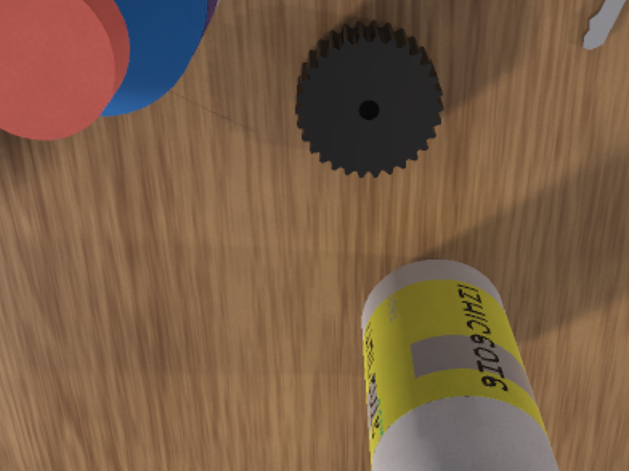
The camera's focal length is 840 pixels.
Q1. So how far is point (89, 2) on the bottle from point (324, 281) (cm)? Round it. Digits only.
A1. 19

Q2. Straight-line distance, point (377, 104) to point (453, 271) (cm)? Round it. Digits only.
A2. 7

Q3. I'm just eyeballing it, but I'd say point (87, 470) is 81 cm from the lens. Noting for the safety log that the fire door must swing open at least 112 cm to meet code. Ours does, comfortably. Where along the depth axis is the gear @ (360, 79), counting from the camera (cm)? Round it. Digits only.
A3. 27

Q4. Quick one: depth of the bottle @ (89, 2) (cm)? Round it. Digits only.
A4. 15

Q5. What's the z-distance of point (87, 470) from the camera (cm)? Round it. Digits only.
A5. 37

